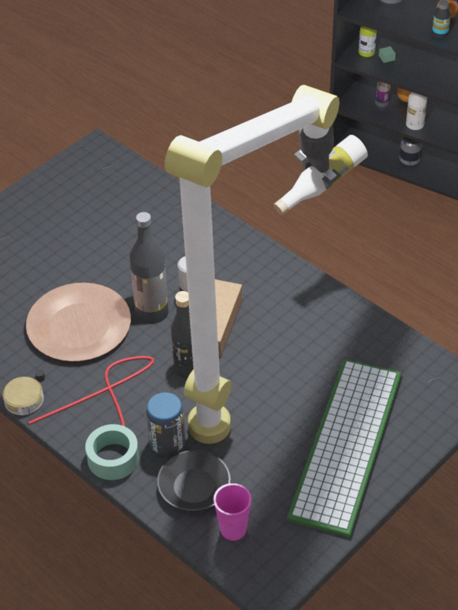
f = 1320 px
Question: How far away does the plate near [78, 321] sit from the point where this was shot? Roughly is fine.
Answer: 3 meters

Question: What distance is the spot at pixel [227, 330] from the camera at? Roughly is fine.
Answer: 2.9 meters

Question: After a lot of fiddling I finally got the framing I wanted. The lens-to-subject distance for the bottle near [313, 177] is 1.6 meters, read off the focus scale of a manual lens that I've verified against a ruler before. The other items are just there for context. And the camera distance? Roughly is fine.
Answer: 1.6 meters

